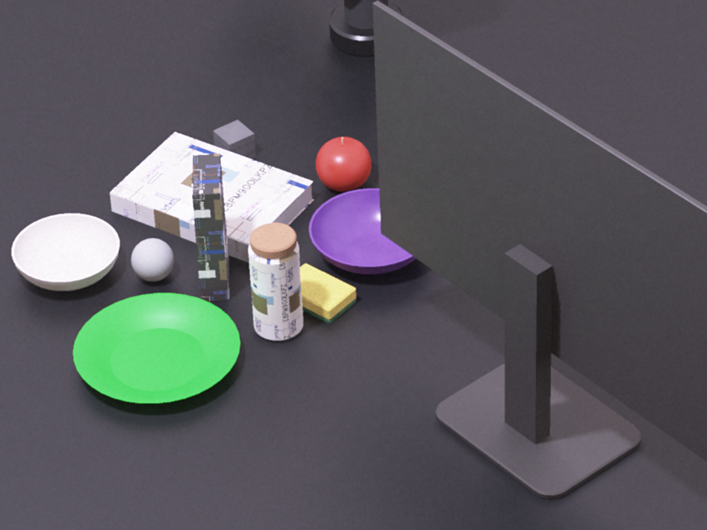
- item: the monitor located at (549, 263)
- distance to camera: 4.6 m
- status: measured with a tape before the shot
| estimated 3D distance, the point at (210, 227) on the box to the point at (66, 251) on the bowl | 0.4 m |
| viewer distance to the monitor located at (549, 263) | 4.6 m |
